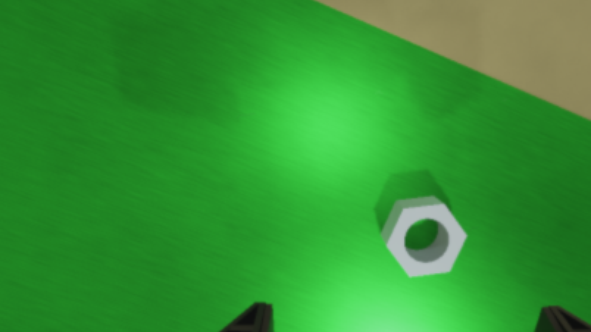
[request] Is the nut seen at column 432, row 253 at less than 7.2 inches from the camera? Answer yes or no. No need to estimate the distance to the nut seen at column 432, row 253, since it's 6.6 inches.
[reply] Yes
